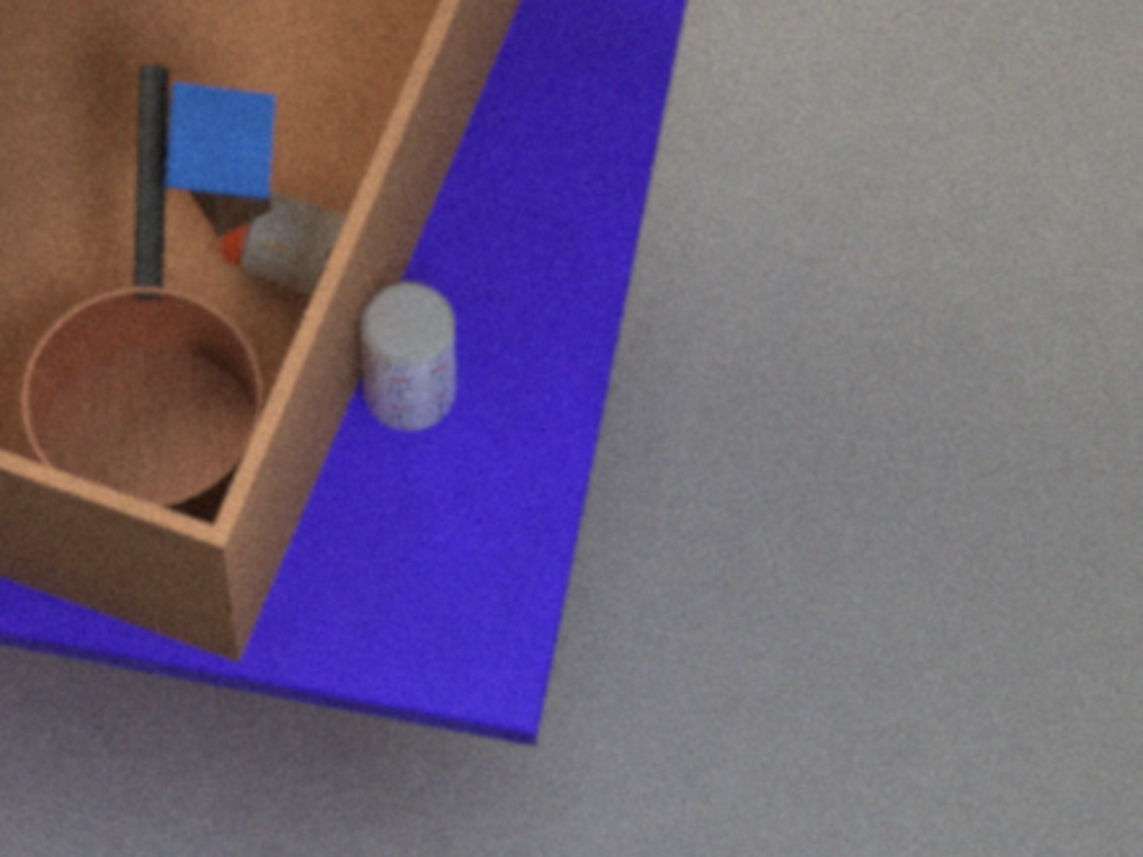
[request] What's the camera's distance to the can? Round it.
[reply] 342cm.
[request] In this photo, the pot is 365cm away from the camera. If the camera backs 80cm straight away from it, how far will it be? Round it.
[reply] 445cm.
